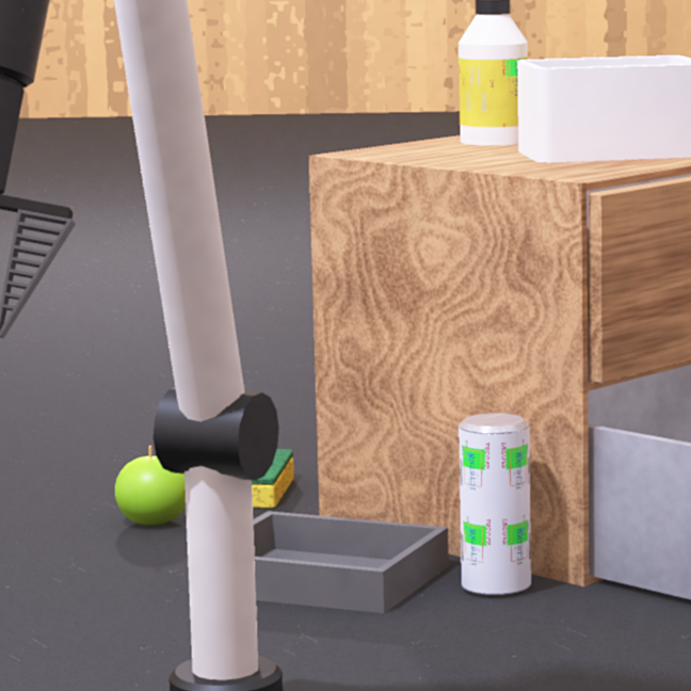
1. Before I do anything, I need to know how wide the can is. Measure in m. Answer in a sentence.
I'd estimate 0.05 m.
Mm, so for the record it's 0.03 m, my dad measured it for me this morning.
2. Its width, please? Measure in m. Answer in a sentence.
No need to estimate: it's 0.03 m.
